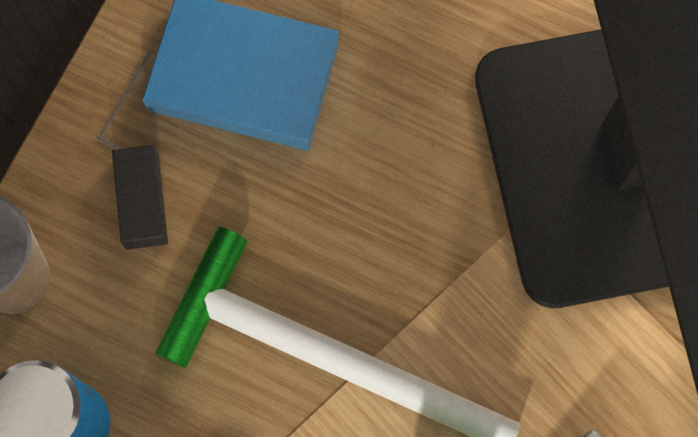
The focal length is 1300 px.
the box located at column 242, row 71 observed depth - 104.6 cm
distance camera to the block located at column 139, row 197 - 102.1 cm
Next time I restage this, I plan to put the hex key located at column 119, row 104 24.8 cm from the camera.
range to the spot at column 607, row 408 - 100.3 cm
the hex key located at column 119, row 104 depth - 106.6 cm
